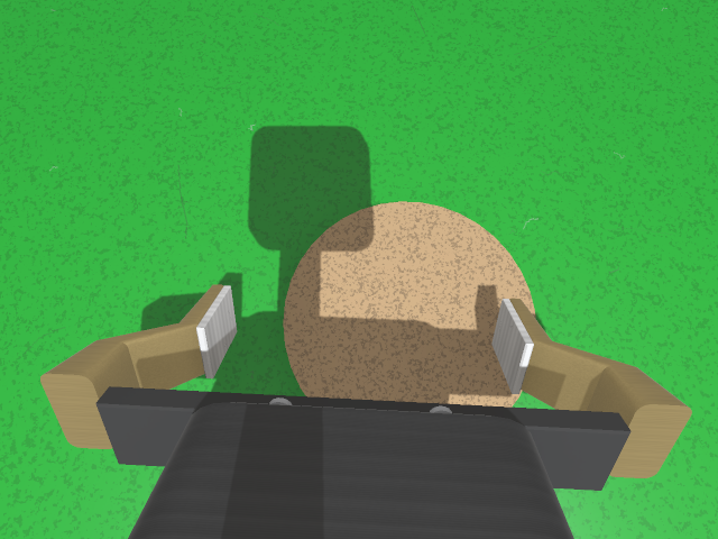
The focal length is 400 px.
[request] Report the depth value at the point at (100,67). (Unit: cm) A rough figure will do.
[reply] roughly 18 centimetres
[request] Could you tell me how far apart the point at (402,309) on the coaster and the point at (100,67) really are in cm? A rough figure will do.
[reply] roughly 17 centimetres
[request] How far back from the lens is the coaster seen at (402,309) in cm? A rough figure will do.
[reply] roughly 15 centimetres
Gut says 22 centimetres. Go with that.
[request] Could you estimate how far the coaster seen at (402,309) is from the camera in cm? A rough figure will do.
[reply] roughly 15 centimetres
